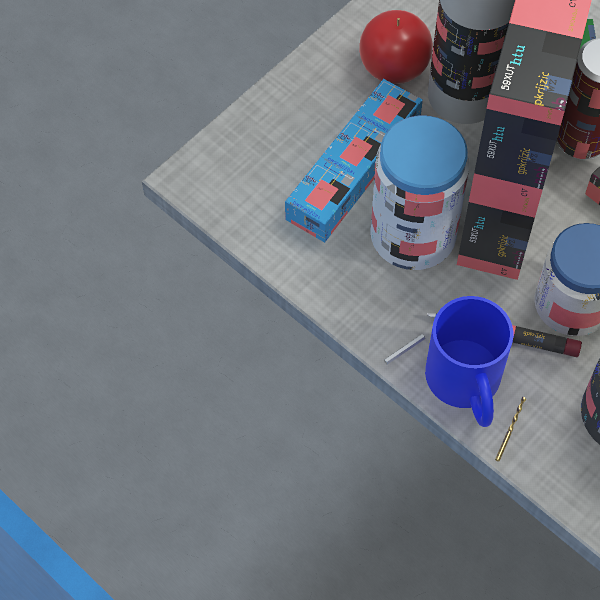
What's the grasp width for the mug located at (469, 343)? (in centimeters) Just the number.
6.8
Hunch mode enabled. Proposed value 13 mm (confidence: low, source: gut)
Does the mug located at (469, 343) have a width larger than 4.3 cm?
yes
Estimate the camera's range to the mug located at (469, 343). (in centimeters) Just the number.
128.6
